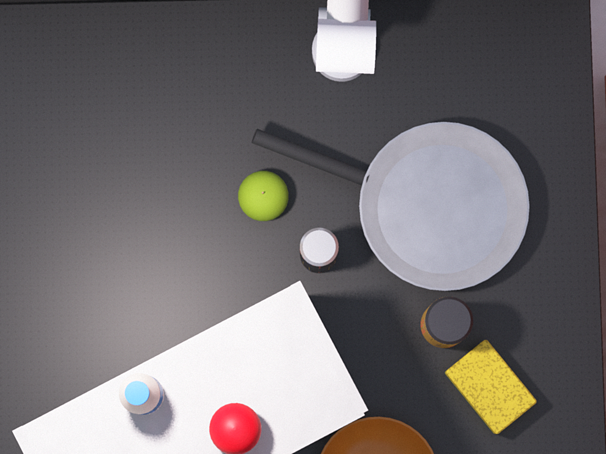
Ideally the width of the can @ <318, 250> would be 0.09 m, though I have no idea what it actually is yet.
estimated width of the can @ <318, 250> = 0.05 m
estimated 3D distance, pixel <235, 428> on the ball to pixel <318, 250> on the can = 0.34 m
